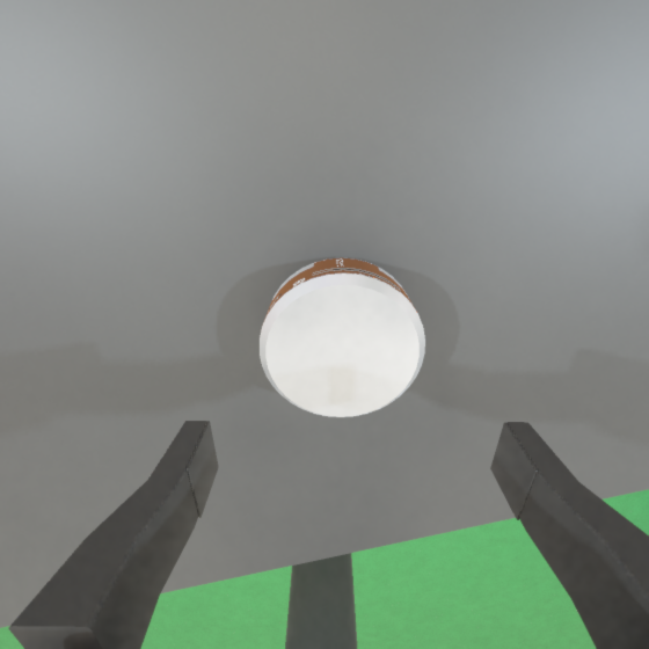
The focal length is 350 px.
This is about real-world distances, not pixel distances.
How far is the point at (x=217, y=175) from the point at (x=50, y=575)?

15.7 inches

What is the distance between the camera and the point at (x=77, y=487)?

10.6 inches

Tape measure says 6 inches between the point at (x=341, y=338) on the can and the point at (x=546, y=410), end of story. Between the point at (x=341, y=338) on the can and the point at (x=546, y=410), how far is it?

6 inches

